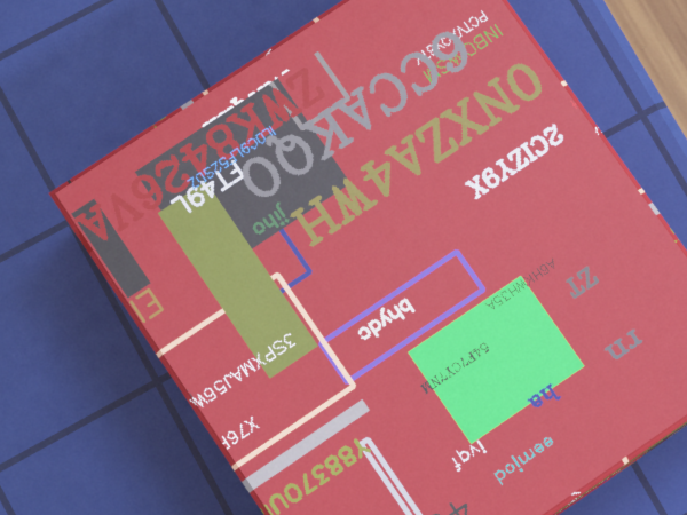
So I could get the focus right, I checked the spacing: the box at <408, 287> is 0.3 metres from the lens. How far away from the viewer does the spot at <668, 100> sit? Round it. about 0.94 metres
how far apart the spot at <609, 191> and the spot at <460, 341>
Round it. about 0.03 metres
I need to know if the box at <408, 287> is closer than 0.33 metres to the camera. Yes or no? yes
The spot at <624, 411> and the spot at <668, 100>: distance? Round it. about 0.66 metres
